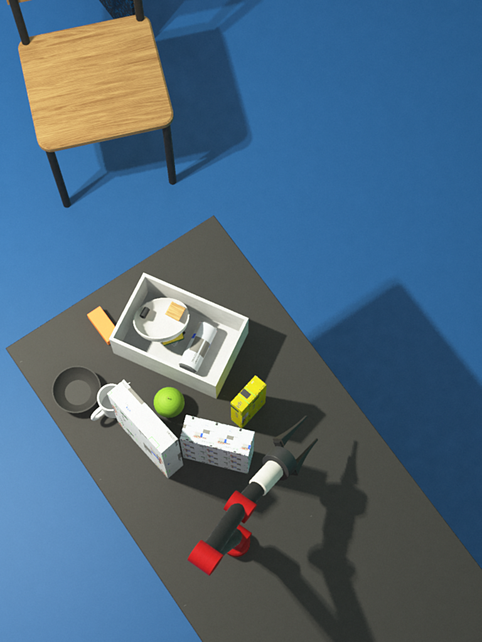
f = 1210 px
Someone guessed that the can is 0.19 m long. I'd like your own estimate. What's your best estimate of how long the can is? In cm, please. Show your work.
Distance from the camera ~ 315.5 cm
Opposite edges: (186, 370), (209, 323)
Span in pixels = sqrt((209 - 186)**2 + (370 - 323)**2) = 52 px
True span = distance from the camera * span in pixels / focal length = 315.5 * 52 / 1210 = 13.6 cm
